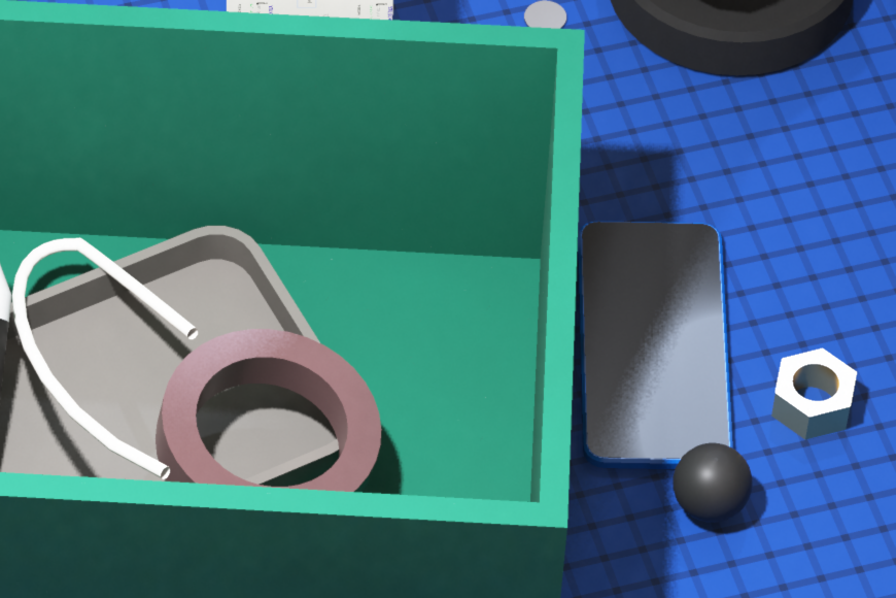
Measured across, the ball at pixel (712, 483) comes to 4 cm.
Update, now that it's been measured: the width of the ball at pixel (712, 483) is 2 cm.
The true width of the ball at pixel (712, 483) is 2 cm.
